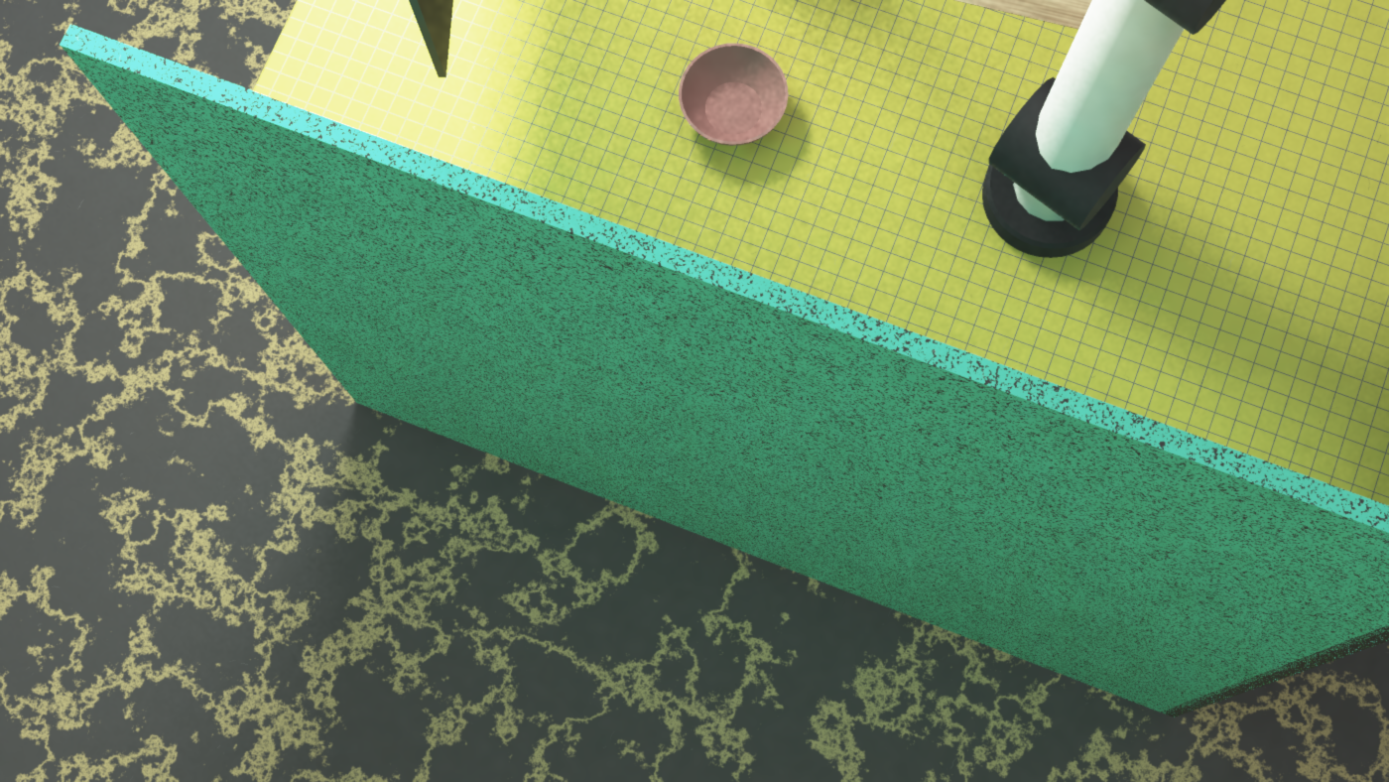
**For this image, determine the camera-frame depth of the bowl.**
185 cm

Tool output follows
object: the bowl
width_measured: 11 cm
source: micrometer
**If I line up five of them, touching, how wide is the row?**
55 cm

